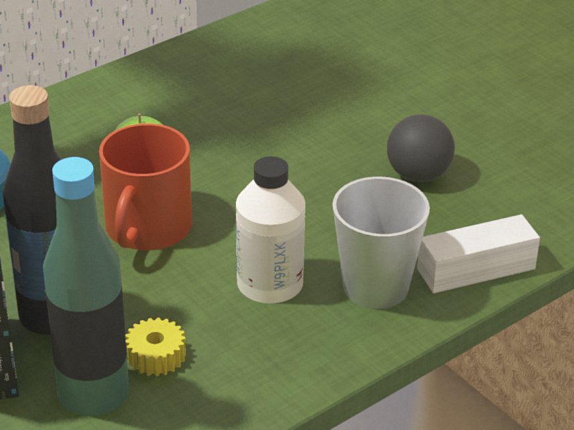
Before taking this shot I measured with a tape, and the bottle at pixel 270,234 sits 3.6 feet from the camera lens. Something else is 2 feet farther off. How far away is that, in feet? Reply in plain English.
That comes to 5.6 feet.
